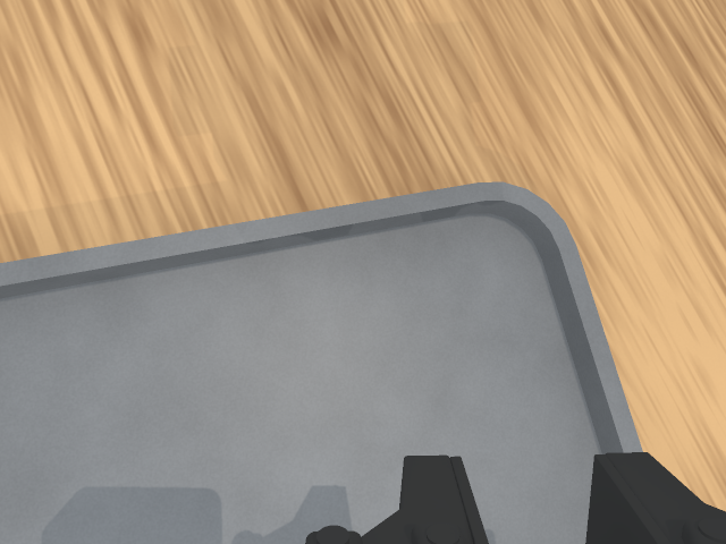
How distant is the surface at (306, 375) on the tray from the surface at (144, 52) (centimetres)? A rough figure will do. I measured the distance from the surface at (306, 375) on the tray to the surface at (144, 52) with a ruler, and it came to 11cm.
11
